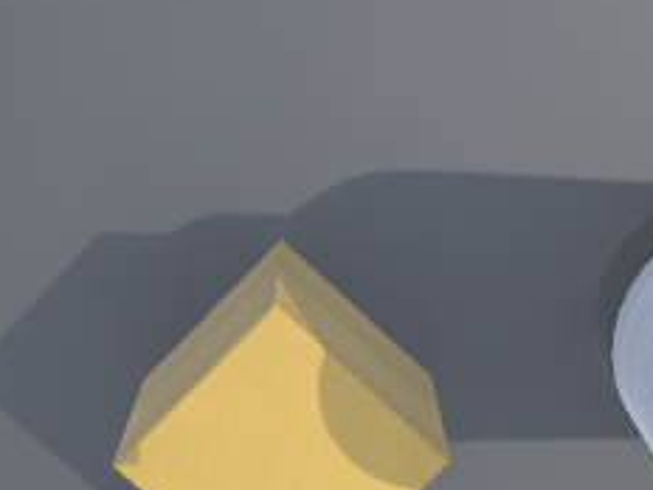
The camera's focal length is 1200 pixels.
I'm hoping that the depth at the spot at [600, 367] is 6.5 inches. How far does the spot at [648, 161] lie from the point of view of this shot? 8.2 inches
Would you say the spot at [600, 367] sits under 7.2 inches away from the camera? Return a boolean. false
